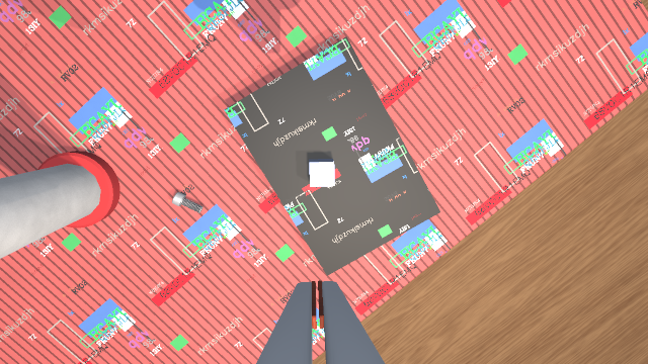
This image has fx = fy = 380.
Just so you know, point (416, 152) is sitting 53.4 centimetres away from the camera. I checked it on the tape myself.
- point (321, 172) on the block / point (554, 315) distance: 166.1 centimetres
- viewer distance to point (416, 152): 53.4 centimetres
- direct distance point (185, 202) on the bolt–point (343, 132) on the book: 23.3 centimetres
